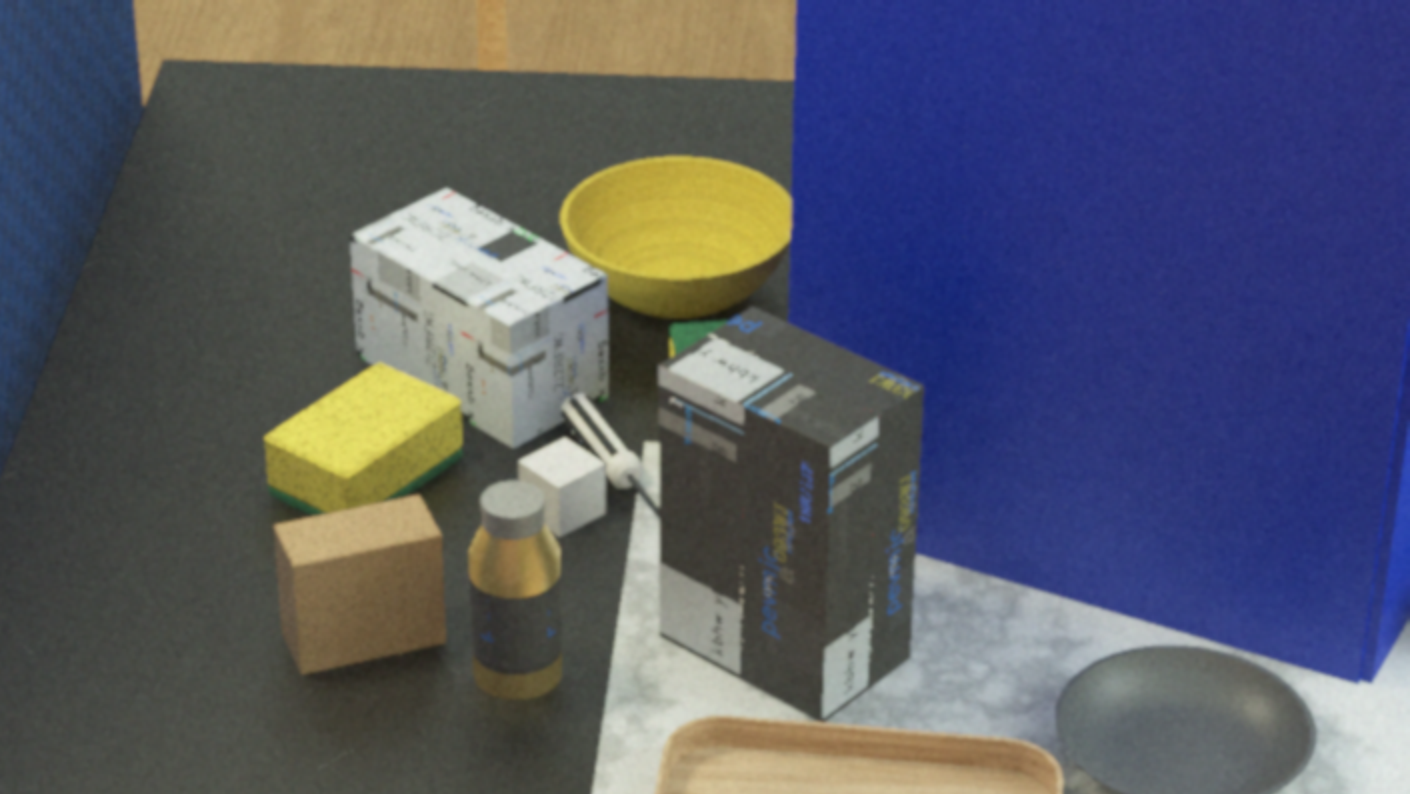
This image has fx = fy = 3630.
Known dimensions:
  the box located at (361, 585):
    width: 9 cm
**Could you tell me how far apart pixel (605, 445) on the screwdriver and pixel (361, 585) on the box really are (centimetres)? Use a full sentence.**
The segment joining pixel (605, 445) on the screwdriver and pixel (361, 585) on the box has a length of 22cm.

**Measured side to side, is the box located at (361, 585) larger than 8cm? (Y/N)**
Y

